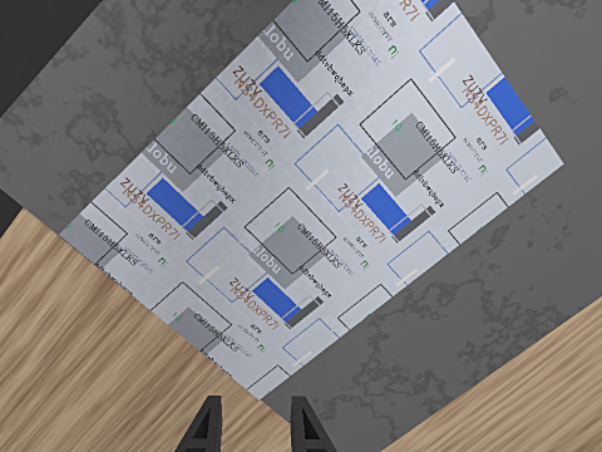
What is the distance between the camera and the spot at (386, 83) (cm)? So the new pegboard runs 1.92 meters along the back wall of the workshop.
31.2 cm
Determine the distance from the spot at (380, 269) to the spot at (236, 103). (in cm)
16.4 cm
